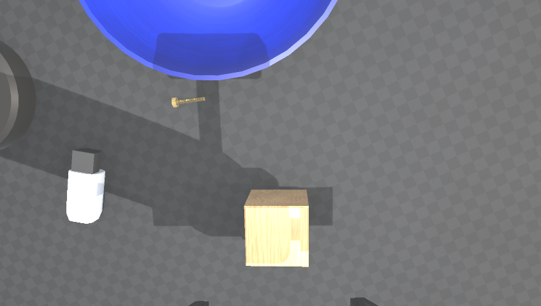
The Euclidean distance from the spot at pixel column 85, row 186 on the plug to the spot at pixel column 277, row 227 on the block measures 14 centimeters.
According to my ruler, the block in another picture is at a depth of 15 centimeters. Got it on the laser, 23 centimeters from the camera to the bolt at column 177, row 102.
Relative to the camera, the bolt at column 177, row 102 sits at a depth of 23 centimeters.
